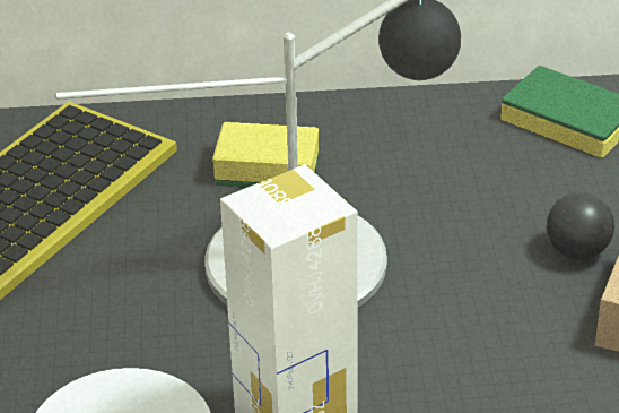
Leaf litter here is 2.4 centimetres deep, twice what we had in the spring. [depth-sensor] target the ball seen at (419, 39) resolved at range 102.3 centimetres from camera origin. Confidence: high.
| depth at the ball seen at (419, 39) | 102.3 centimetres |
